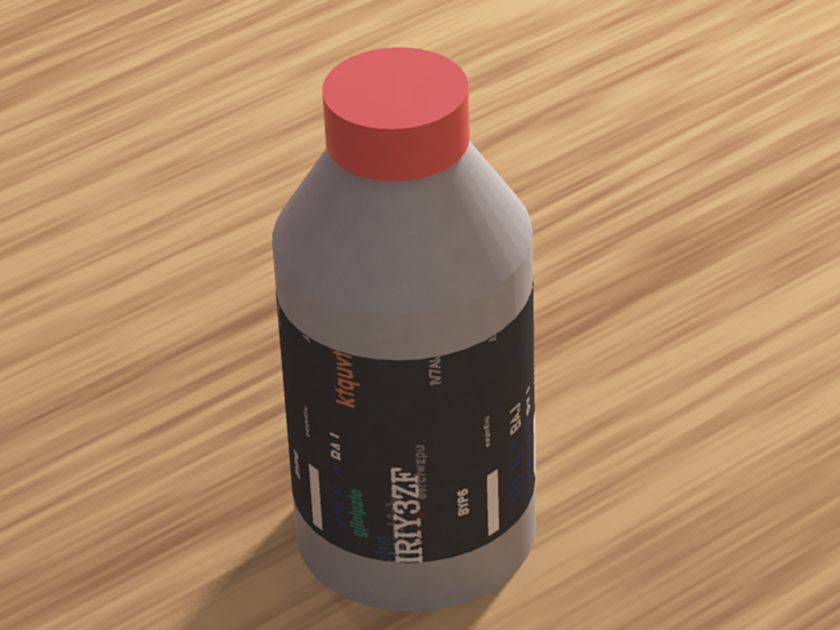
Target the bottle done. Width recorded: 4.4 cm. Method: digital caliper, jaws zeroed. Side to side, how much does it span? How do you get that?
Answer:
Physical size = 4.4 cm (as stated)
No estimate is needed, so the answer is 4.4 cm.
